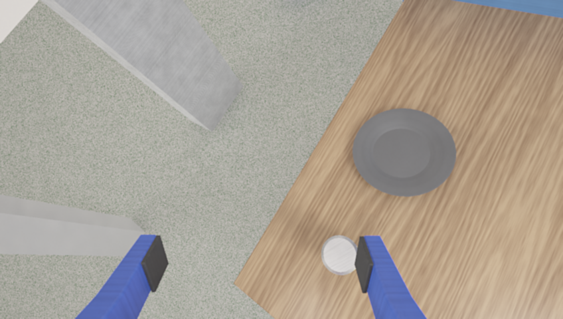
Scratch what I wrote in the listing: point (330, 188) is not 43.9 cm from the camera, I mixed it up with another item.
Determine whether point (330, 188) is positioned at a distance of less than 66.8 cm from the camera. Yes
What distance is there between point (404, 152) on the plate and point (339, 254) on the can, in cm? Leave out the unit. 26.5
